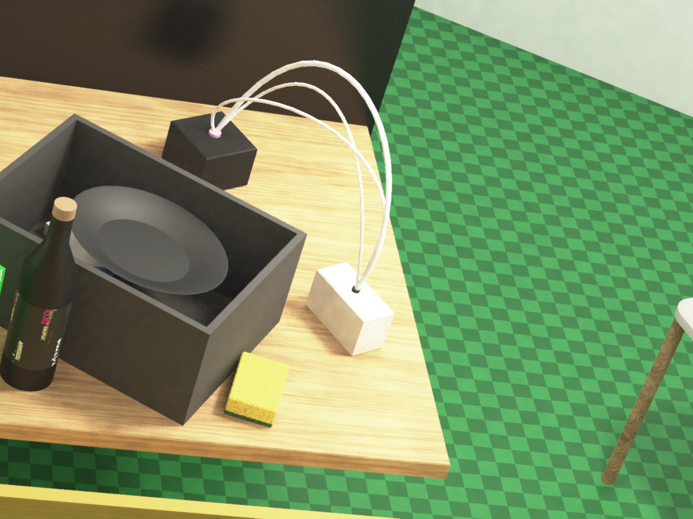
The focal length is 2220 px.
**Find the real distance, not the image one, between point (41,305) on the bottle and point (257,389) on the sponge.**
About 1.1 feet.

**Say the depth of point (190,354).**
About 9.9 feet.

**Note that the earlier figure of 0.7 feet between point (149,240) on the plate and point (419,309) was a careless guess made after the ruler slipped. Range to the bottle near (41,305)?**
About 9.7 feet.

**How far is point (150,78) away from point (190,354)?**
About 2.6 feet.

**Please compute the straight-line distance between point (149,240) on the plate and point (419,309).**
About 5.2 feet.

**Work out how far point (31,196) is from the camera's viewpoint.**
About 10.7 feet.

